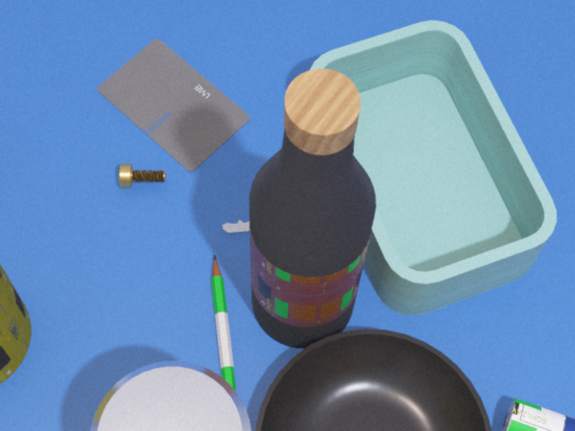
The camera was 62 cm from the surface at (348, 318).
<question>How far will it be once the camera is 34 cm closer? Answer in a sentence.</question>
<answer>That would be 28 cm.</answer>
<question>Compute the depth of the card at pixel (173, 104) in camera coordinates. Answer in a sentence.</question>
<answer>It's 68.9 cm away.</answer>
